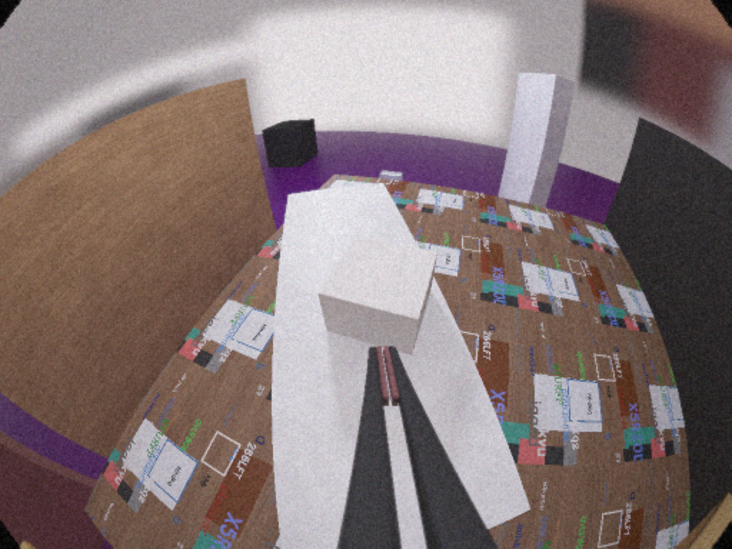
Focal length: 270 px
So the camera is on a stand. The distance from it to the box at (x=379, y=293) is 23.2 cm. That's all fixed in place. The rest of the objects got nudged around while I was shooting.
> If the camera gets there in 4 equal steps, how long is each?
That comes to 5.8 cm.
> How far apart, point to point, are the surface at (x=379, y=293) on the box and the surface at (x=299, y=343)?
Straight line: 9.9 cm.
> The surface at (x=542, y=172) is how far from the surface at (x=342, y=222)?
I get 75.3 cm.
